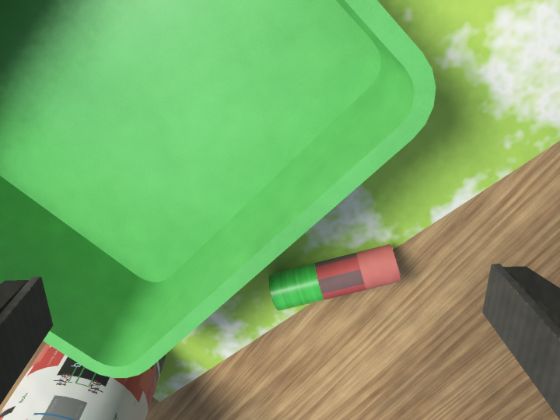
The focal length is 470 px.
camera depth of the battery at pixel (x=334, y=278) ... 0.25 m
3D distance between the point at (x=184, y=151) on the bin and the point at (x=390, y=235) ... 0.12 m
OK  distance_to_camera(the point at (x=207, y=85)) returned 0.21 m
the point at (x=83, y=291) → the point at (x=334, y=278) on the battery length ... 0.12 m
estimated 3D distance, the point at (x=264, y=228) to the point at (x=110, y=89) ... 0.1 m
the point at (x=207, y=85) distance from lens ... 0.21 m
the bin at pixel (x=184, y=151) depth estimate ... 0.22 m
